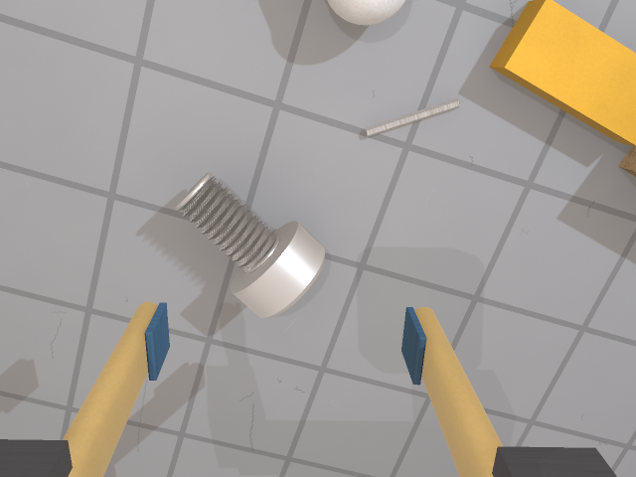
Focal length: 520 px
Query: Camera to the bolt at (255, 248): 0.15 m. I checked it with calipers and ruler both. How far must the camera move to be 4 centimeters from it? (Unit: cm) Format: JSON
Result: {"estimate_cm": 11}
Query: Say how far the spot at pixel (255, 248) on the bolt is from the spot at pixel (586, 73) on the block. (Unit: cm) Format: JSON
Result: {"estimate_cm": 10.6}
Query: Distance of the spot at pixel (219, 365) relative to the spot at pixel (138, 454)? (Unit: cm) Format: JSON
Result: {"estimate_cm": 5.1}
